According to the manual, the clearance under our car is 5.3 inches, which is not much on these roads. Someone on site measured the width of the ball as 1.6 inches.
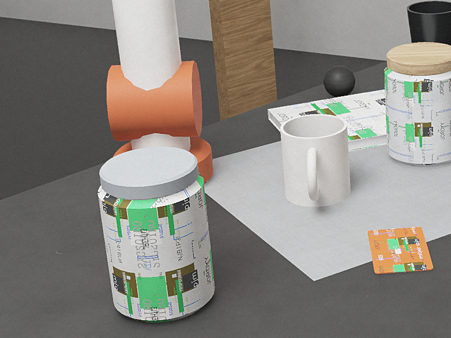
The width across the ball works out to 1.6 inches.
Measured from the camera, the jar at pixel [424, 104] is 43.9 inches away.
